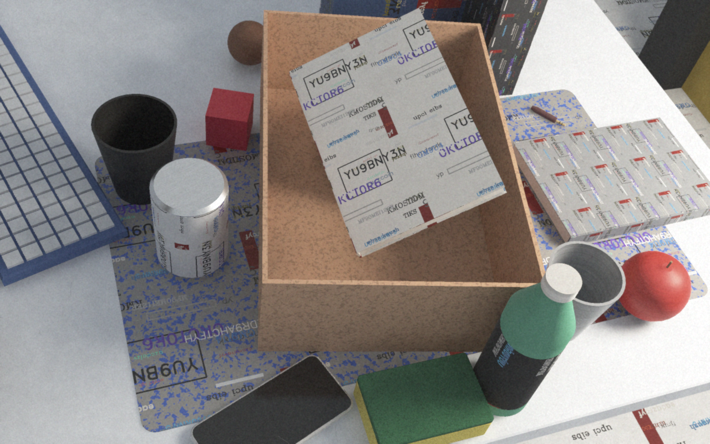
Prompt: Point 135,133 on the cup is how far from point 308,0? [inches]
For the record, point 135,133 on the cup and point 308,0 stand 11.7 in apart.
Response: 11.7 in

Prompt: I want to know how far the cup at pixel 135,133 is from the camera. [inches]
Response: 26.1 in

